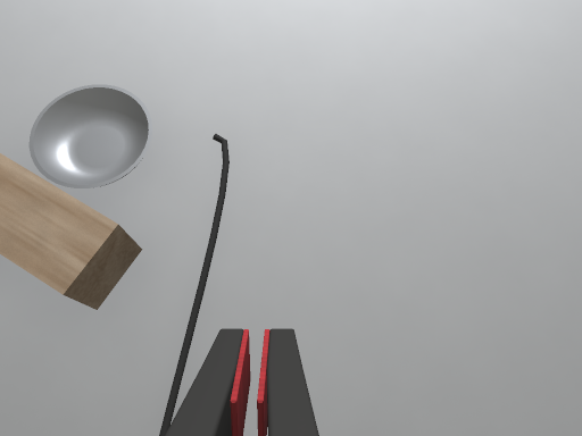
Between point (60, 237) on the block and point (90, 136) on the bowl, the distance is 116 millimetres.
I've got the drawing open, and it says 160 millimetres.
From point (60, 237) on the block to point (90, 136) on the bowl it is 160 millimetres.
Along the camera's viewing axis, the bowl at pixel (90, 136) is 502 millimetres out.
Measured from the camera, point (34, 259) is 379 millimetres away.
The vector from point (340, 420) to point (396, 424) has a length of 51 millimetres.
